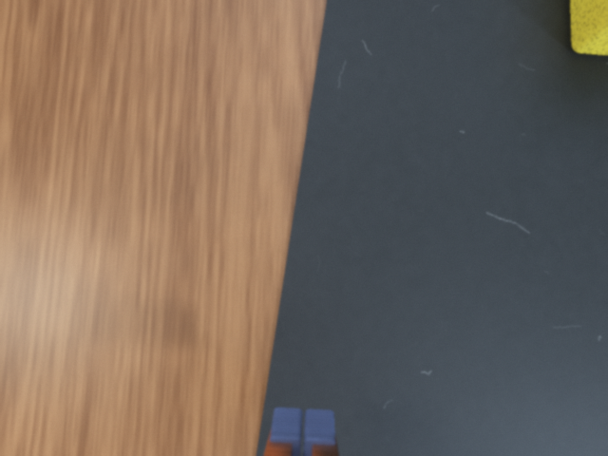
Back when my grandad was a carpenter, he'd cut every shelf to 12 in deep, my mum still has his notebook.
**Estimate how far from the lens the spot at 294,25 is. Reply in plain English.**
It's about 9.3 in away.

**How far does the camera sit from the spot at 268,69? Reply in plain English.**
9.1 in.

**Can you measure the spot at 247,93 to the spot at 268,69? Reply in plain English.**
I get 0.5 in.

